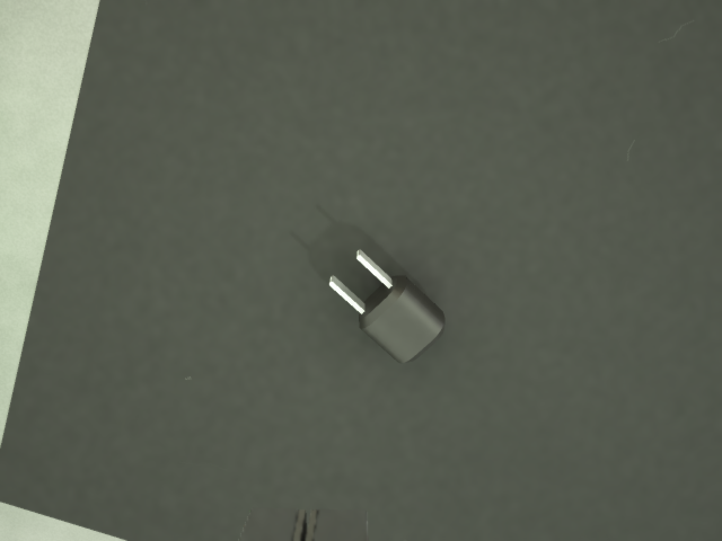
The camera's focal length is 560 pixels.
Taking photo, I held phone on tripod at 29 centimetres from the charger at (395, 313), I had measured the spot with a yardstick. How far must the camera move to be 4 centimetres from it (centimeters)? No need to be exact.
25 centimetres
